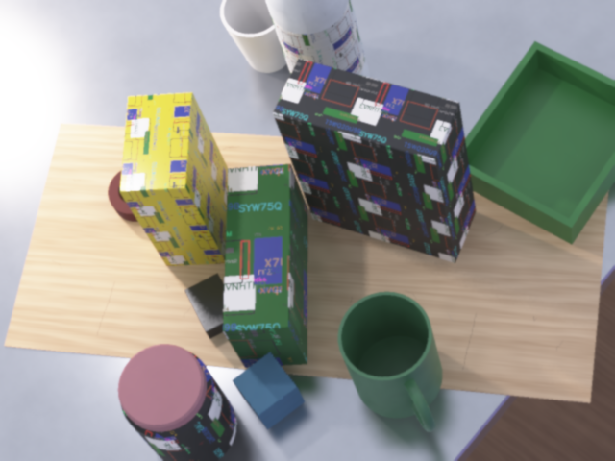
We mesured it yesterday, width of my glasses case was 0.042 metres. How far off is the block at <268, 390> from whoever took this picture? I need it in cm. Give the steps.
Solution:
Real span: about 4.3 cm
Opposite edges: (249, 405), (287, 376)
Span in the image = sqrt((287 - 249)^2 + (405 - 376)^2) = 48 px
Focal length: about 1500 px
Distance from the camera = focal length * real span / span in the image = 1500 * 4.3 / 48 = 134.4 cm
